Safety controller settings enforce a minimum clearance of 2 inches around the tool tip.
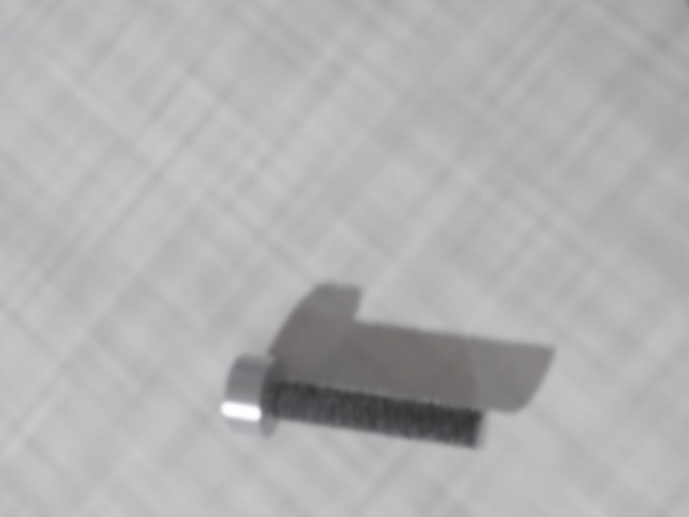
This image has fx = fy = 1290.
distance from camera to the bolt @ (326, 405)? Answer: 9 inches
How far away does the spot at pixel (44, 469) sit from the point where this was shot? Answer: 10 inches
